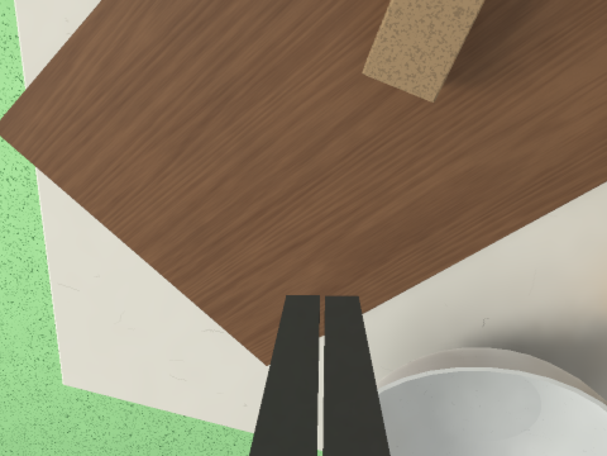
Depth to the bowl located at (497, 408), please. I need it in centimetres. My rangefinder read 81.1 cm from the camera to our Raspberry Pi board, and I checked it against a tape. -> 42.2
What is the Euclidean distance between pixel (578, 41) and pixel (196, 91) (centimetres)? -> 18.6
